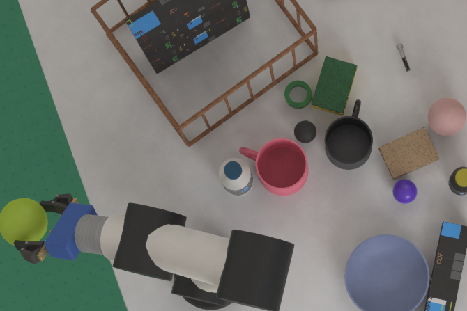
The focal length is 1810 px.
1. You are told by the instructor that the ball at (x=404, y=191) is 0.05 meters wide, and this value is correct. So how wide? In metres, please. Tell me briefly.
0.05 meters
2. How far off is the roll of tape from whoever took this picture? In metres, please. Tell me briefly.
3.82 meters.
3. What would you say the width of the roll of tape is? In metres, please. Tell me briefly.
0.06 meters
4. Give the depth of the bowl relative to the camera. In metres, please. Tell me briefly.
Depth: 3.76 meters.
